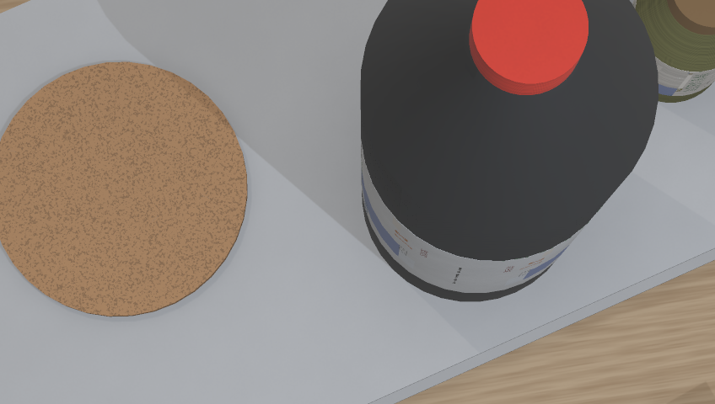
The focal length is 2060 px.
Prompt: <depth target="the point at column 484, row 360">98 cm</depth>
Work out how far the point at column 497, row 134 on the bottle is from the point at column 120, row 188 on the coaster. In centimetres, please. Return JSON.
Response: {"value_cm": 30.3}

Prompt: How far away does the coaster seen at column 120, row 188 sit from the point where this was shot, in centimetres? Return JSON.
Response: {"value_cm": 83.8}

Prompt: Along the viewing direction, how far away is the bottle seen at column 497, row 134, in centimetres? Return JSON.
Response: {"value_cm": 56.7}

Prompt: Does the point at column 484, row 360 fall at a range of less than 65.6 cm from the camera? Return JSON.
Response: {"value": false}

